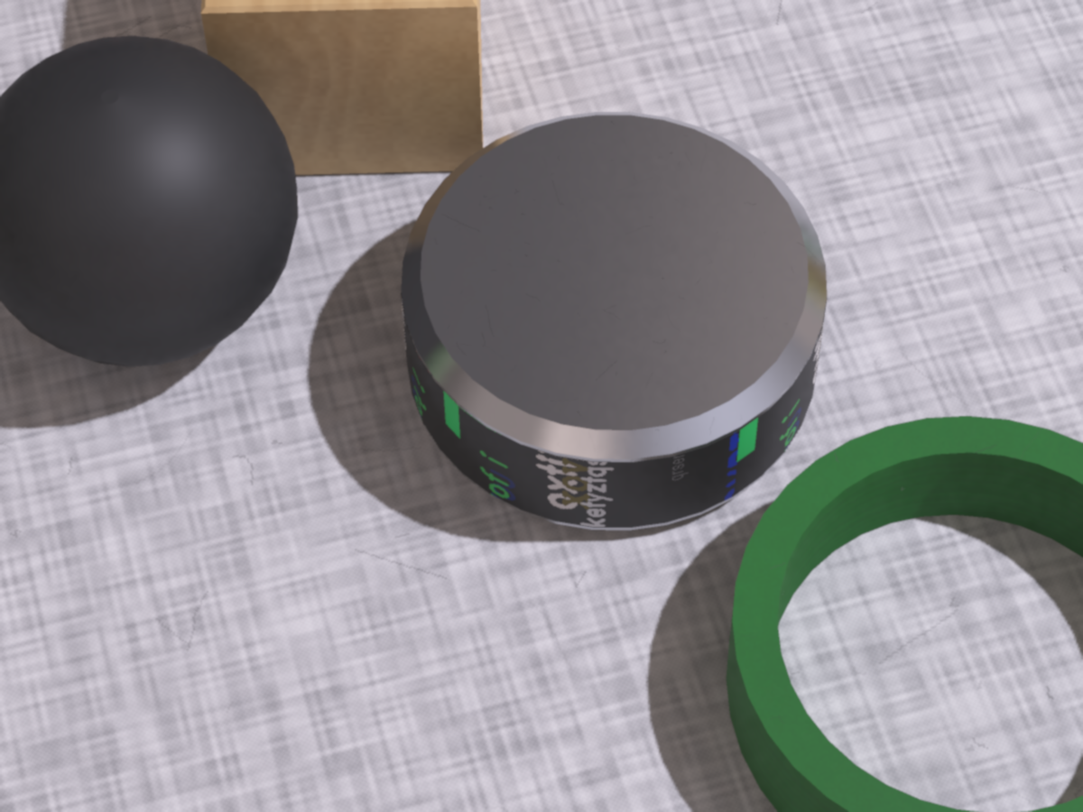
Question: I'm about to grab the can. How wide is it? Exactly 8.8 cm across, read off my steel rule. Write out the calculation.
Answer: Real span = 8.8 cm (as stated)
No estimate is needed, so the answer is 8.8 cm.
